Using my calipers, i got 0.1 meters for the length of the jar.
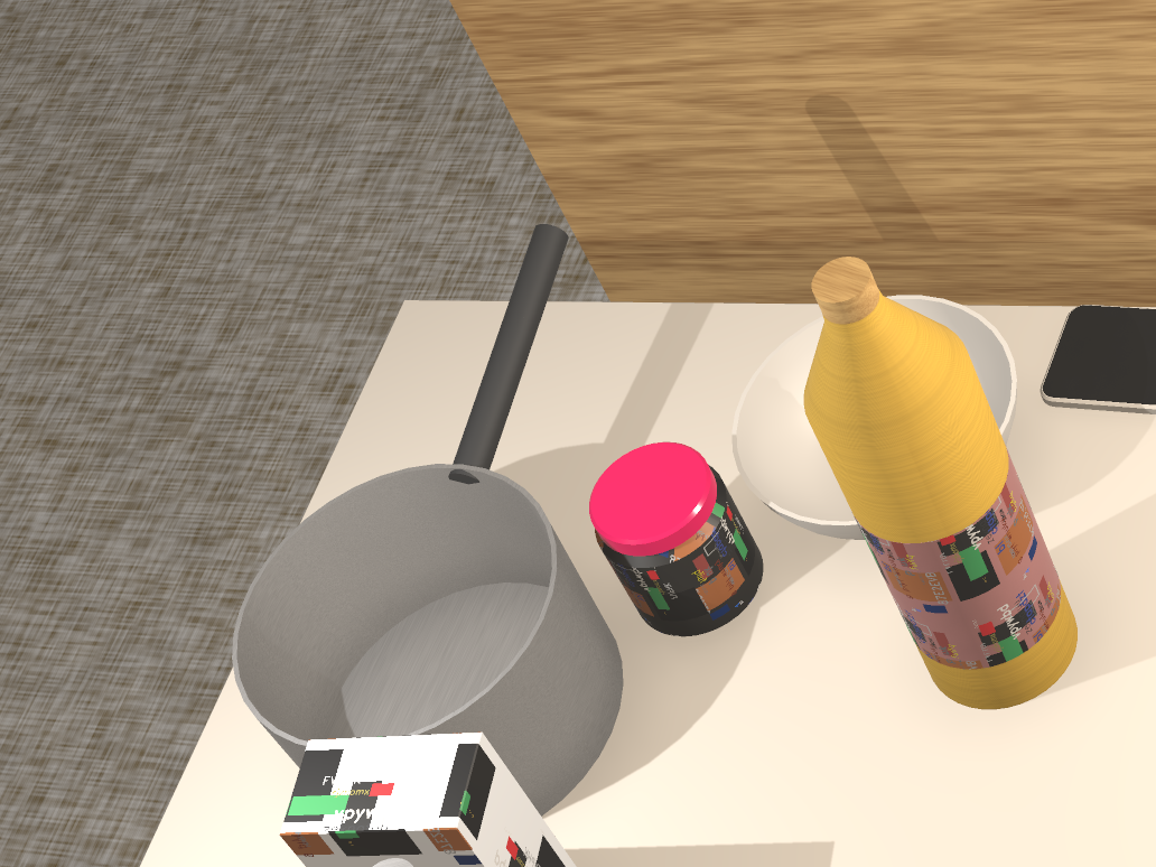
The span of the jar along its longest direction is 0.1 meters.
